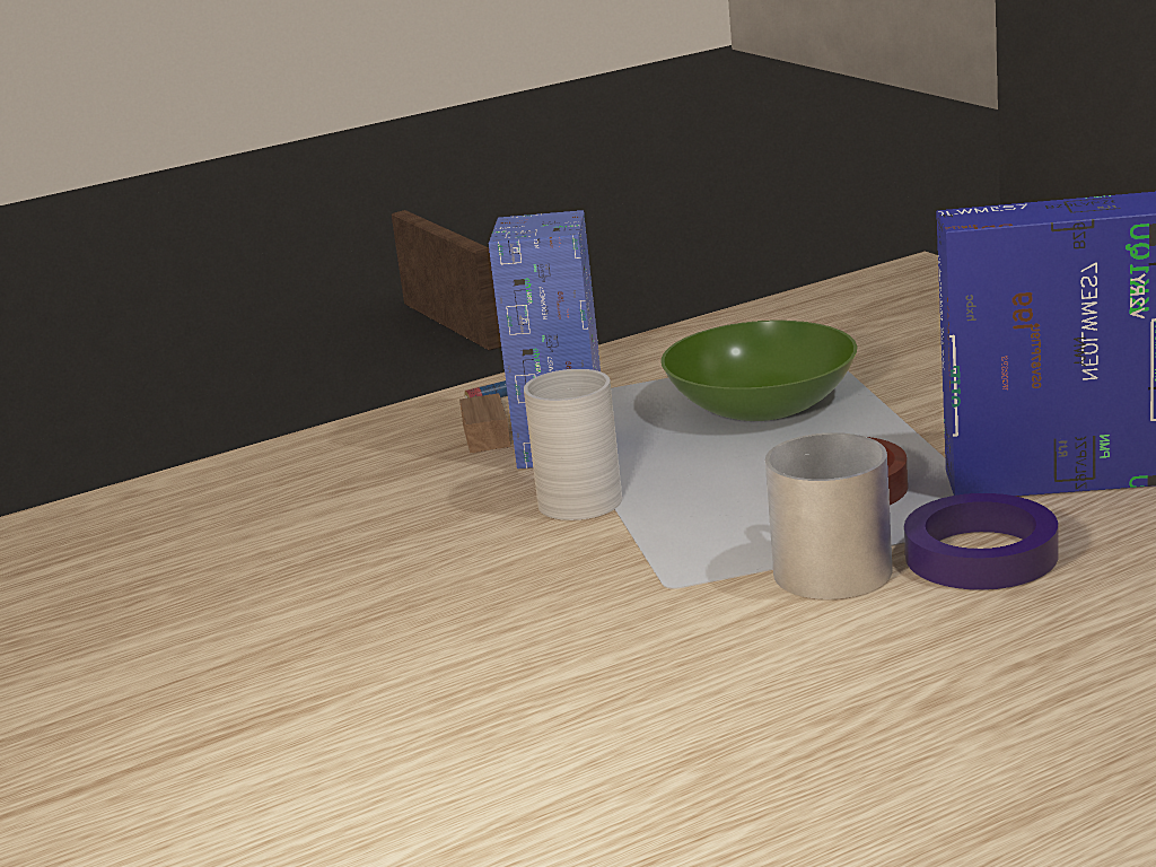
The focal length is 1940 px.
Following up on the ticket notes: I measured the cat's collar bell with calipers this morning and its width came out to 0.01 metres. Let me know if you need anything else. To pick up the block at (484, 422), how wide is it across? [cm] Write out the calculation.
Distance ≈ 163.0 cm
Endpoints: (463, 426), (506, 419)
Size in the image = √((506 - 463)² + (426 - 419)²) = 44 px
Actual size = distance × size in the image / focal length = 163.0 × 44 / 1940 = 3.7 cm
